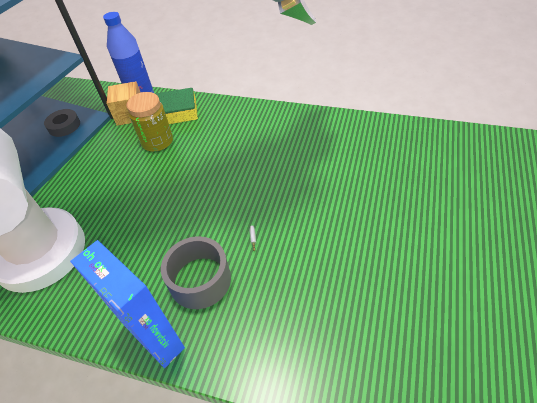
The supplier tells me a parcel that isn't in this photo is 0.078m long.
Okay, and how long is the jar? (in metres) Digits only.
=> 0.109
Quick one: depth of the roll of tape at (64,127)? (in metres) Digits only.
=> 0.836
